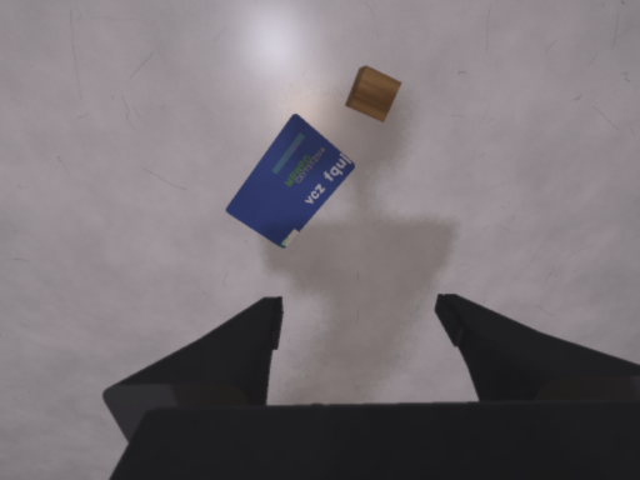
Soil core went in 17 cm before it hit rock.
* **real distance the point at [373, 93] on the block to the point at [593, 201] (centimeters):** 20
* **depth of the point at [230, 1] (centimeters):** 15
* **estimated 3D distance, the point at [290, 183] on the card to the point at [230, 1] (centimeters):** 10
